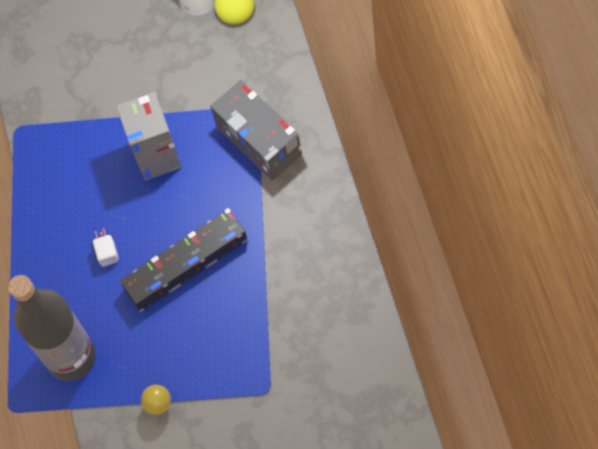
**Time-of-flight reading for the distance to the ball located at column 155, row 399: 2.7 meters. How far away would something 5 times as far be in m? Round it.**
13.5 meters.

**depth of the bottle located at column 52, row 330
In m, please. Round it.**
2.6 meters.

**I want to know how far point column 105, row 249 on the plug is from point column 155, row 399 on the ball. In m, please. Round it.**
0.3 meters.

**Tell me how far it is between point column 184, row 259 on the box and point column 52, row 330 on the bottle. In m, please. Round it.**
0.3 meters.

